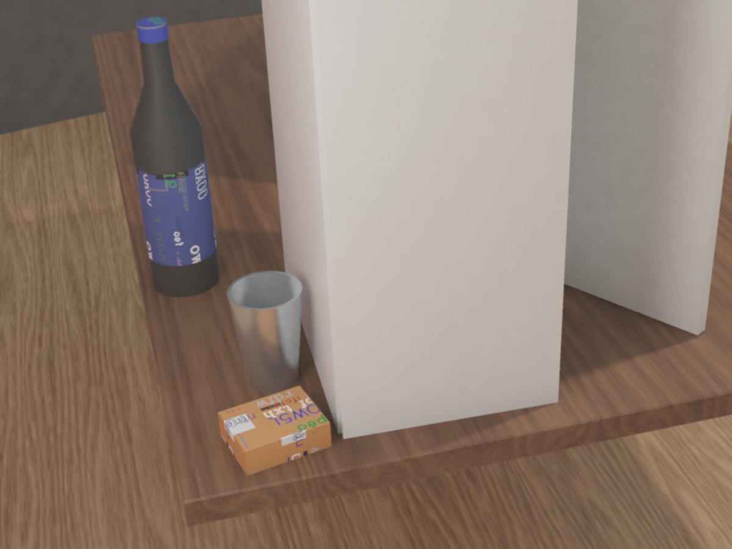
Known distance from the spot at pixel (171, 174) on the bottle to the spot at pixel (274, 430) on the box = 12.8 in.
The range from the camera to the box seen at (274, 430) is 42.1 in.
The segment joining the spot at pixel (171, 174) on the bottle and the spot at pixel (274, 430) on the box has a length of 12.8 in.
